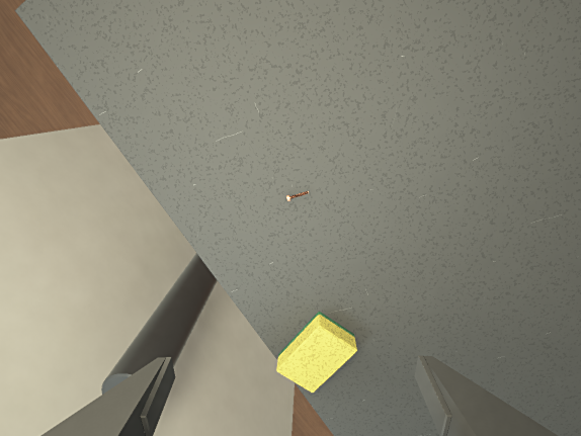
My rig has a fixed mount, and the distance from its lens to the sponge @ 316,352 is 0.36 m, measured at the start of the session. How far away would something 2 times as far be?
0.72 m

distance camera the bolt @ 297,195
About 0.32 m

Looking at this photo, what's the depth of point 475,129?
About 0.3 m

